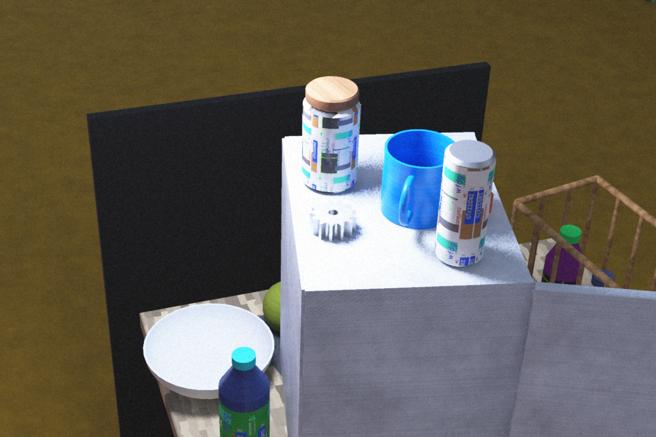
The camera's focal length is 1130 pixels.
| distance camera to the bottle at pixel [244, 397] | 140.2 cm |
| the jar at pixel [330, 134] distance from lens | 128.1 cm |
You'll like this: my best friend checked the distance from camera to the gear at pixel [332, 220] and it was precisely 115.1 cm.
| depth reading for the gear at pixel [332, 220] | 115.1 cm |
